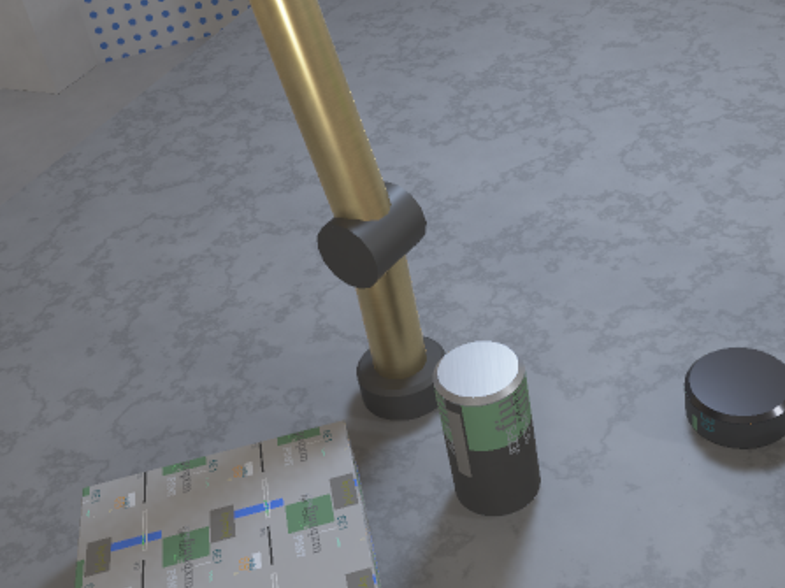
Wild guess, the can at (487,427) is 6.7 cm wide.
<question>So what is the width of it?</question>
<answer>6.3 cm.</answer>
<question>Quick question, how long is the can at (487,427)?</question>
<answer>13.2 cm.</answer>
